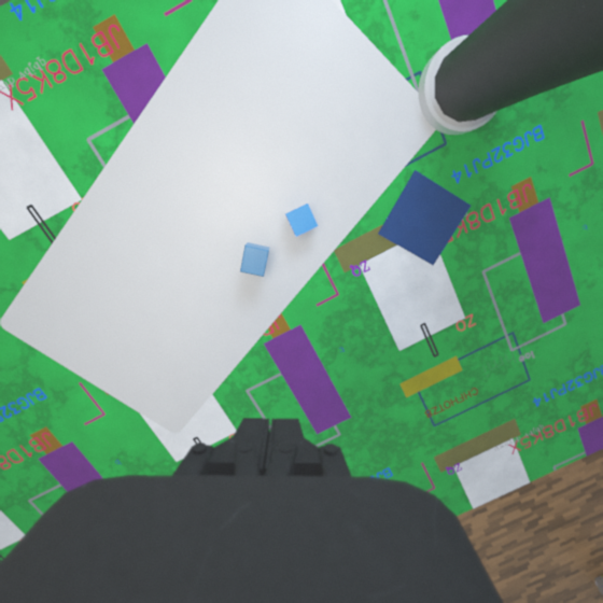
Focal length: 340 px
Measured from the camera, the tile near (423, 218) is 40.8 cm away.
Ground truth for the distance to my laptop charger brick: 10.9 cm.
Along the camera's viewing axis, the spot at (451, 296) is 43.9 cm out.
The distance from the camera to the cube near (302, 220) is 37.4 cm.
